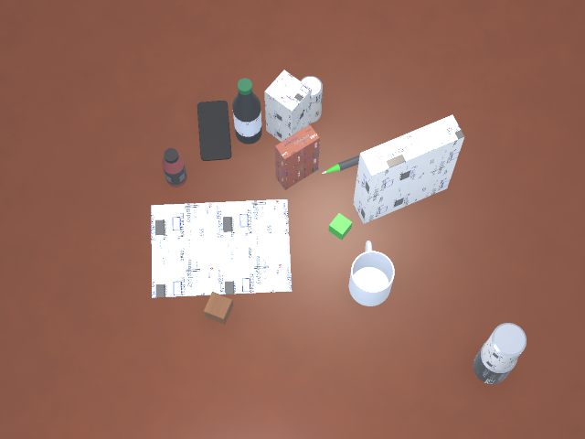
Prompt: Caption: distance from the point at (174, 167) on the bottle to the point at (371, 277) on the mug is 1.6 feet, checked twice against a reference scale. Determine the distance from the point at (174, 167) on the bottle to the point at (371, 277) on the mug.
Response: 1.6 feet.

